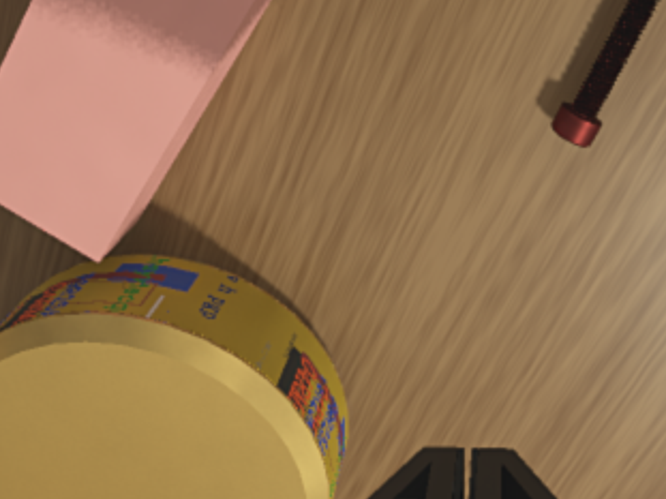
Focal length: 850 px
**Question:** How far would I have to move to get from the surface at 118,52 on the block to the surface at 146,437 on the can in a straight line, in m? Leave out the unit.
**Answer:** 0.076

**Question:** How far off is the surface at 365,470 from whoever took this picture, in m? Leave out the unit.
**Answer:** 0.22

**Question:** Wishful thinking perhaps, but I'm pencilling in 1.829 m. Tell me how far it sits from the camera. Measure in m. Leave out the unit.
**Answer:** 0.22

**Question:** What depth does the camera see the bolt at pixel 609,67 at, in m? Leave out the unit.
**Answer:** 0.159

